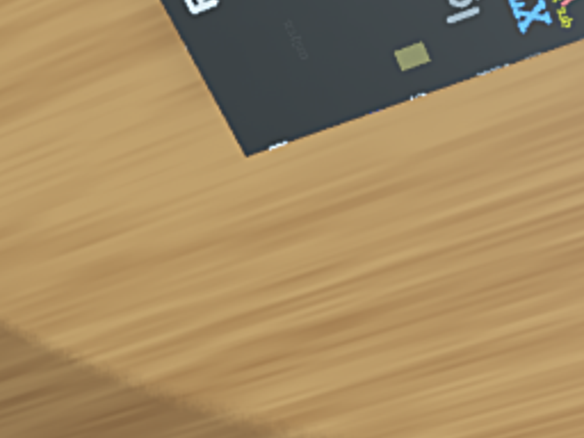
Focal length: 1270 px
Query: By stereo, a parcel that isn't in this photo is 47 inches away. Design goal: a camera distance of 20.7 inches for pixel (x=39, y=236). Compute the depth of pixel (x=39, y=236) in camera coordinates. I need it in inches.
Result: roughly 18.1 inches
